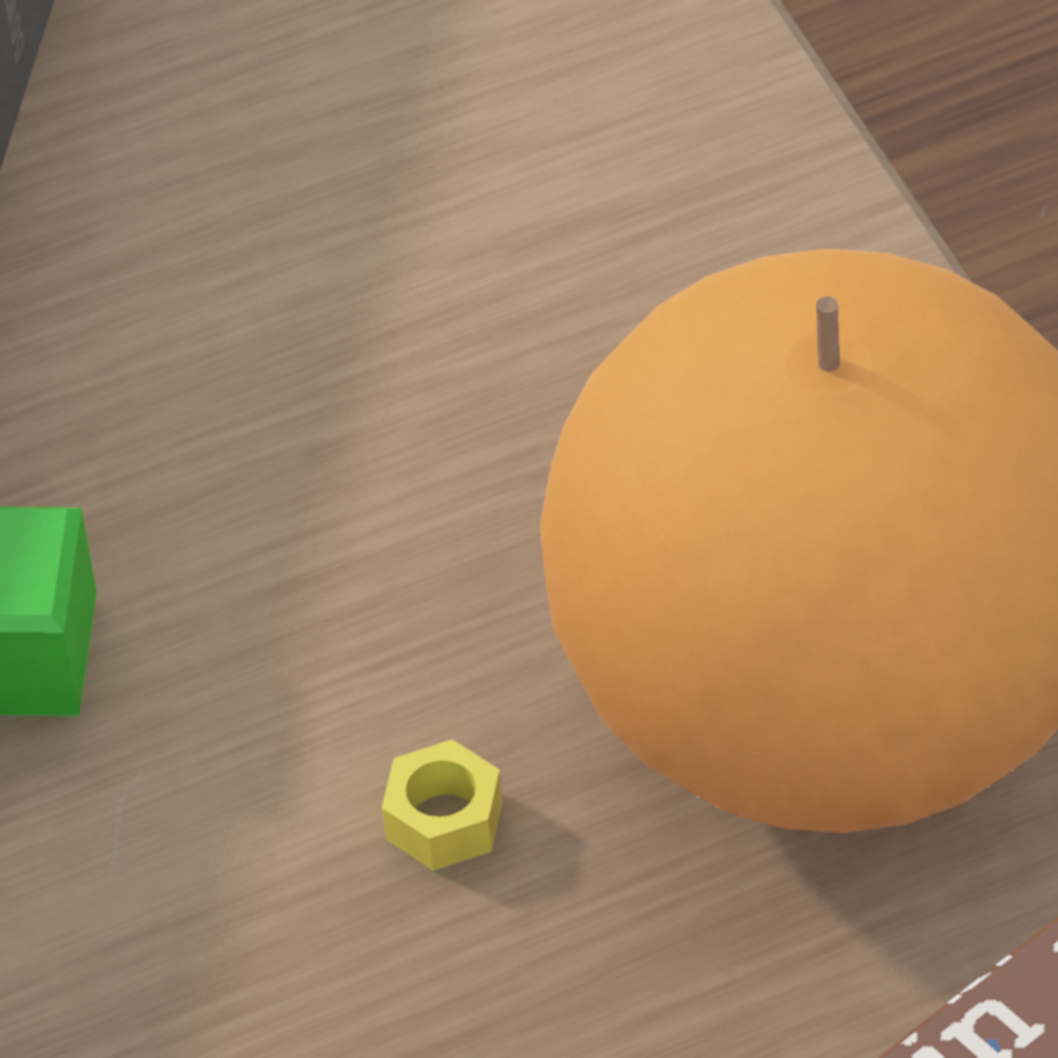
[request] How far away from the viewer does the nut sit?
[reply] approximately 0.733 metres
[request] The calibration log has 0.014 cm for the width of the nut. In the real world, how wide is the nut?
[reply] About 0.014 metres, going by the photo. Is 0.014 cm a typo?
